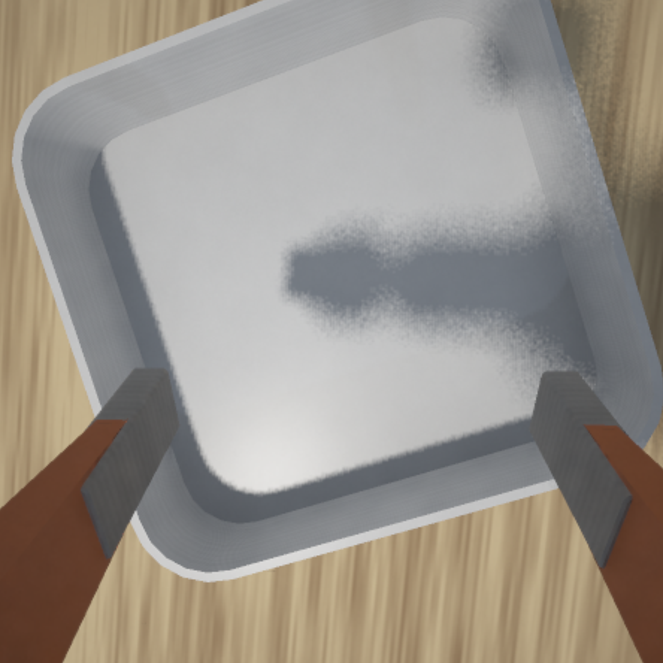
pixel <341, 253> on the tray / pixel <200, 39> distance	9.9 centimeters
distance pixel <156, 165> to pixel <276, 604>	22.2 centimeters
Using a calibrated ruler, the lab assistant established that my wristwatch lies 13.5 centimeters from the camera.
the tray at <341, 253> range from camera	21.6 centimeters
